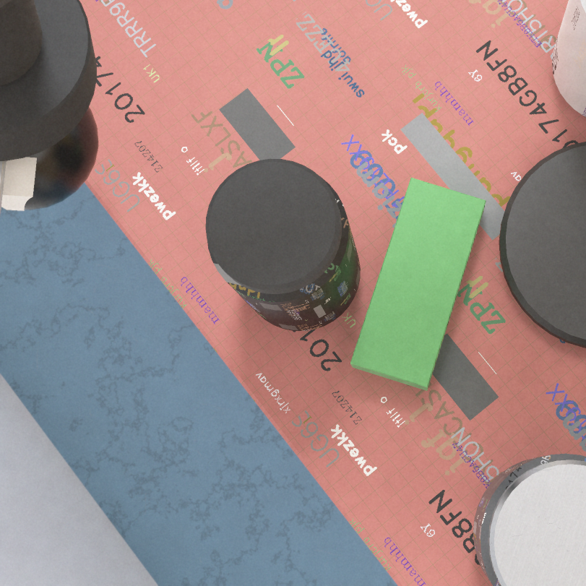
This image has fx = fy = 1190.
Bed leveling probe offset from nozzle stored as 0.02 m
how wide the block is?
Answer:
0.043 m
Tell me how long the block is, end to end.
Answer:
0.108 m
